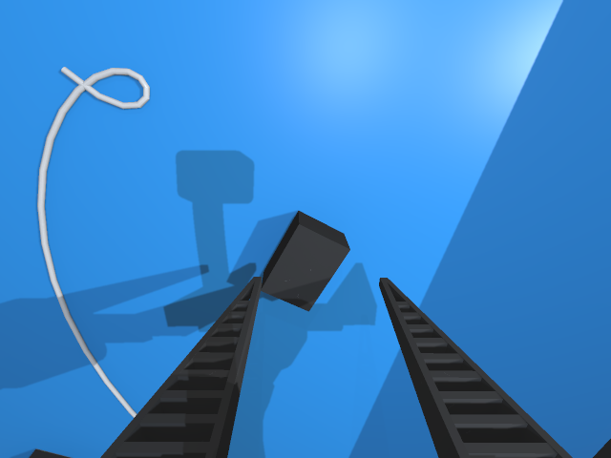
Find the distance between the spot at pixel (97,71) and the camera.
159 mm
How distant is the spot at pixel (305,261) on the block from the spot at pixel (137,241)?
112 mm
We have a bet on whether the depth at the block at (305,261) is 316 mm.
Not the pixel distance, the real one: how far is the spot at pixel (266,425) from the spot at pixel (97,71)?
292 mm
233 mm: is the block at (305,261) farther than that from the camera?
no
